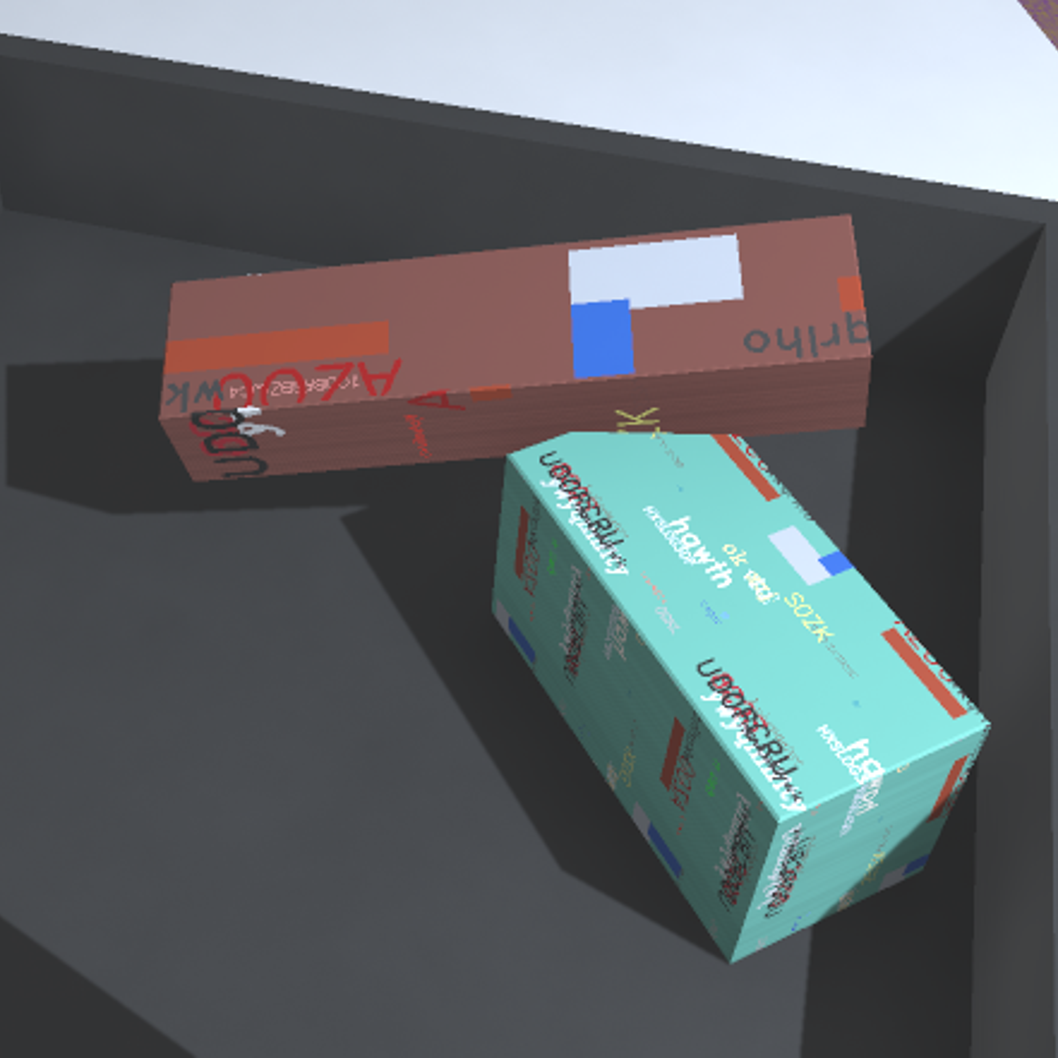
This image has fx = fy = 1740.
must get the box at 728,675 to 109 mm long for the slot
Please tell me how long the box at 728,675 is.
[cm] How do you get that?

Distance from the camera ≈ 48.6 cm
Edge pixels: (581, 432), (889, 887)
Size in the image = √((889 − 581)² + (887 − 432)²) = 549 px
Real size = distance from the camera × size in the image / focal length = 48.6 × 549 / 1740 = 15.3 cm
